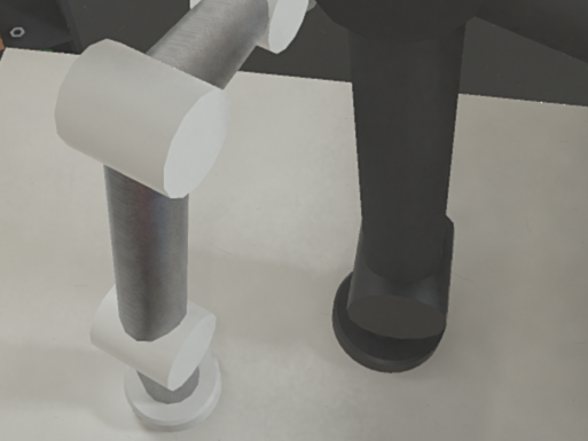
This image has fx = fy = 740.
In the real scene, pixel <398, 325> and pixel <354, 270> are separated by 7.5 cm, point to point.
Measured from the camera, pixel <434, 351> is 90.9 cm away.
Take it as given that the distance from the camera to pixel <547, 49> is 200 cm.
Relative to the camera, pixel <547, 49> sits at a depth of 200 cm.
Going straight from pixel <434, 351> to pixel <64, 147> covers 58.4 cm.
